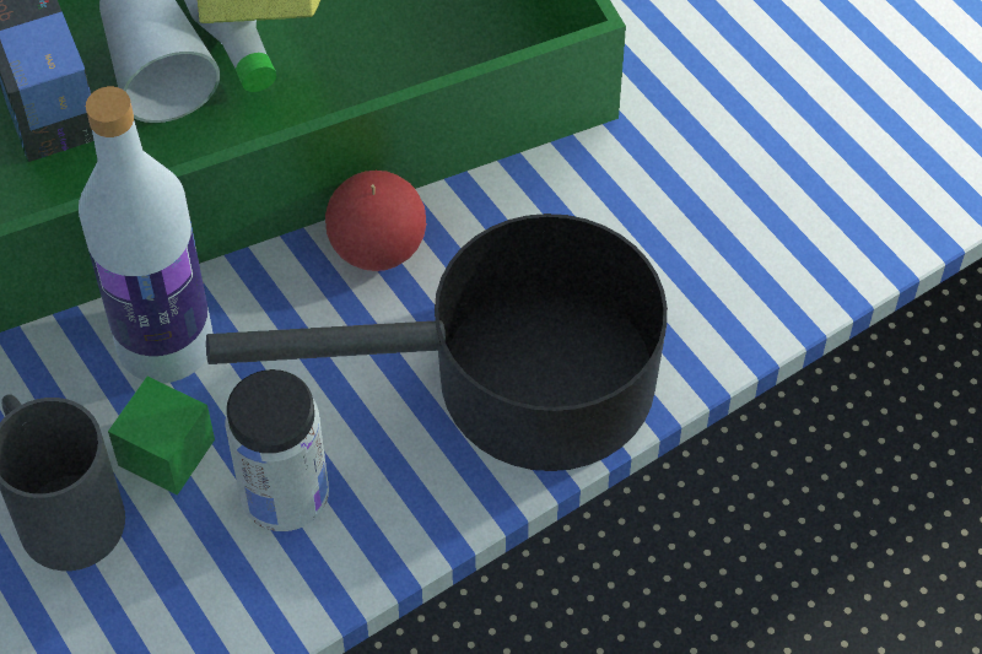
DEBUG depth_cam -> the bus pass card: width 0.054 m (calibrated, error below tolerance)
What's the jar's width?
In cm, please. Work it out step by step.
Distance from the camera: about 146.3 cm
Endpoints: (232, 456), (322, 444)
Size in the image = sqrt((322 - 232)^2 + (456 - 444)^2) = 91 px
Focal length: about 2110 px
Physical size = distance from the camera * size in the image / focal length = 146.3 * 91 / 2110 = 6.3 cm
